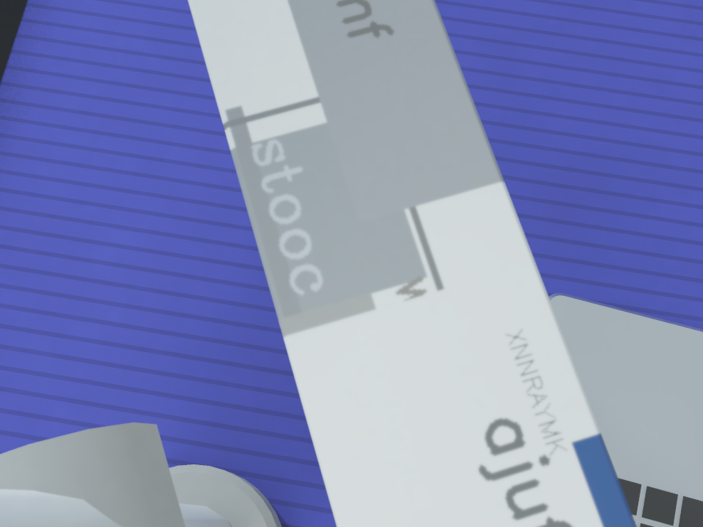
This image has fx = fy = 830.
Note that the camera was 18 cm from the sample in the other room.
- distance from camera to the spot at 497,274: 16.7 cm
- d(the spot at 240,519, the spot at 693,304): 27.6 cm
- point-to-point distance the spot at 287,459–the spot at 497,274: 30.2 cm
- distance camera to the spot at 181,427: 45 cm
